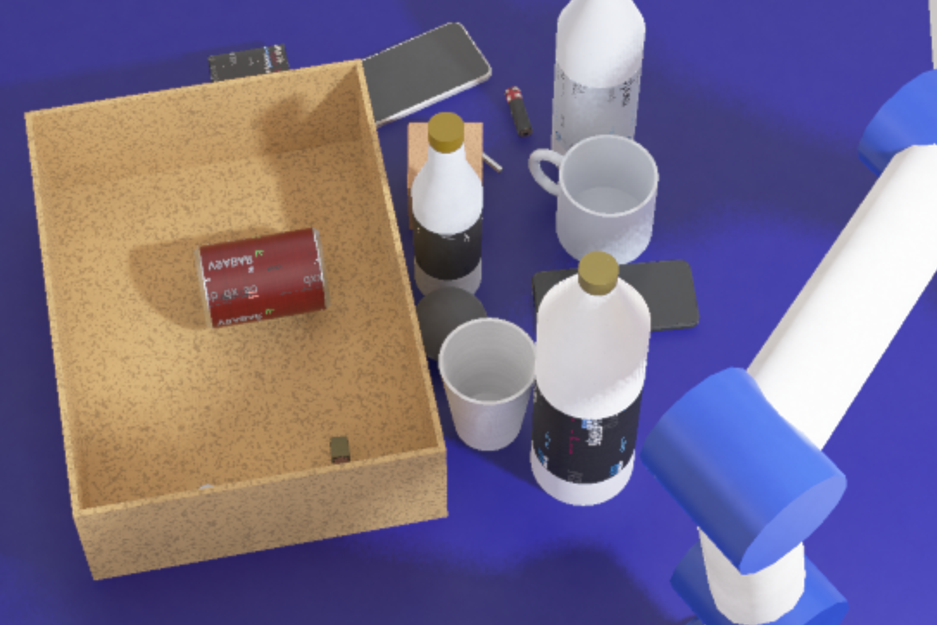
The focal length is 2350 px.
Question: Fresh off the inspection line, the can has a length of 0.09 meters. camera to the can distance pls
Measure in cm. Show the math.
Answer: Physical span = 9.0 cm (from the question)
Endpoints: (201, 288), (326, 267)
Apparent span = √((326 − 201)² + (288 − 267)²) = 127 px
Distance = focal length × physical span ÷ apparent span = 2350 × 9.0 ÷ 127 = 166.5 cm
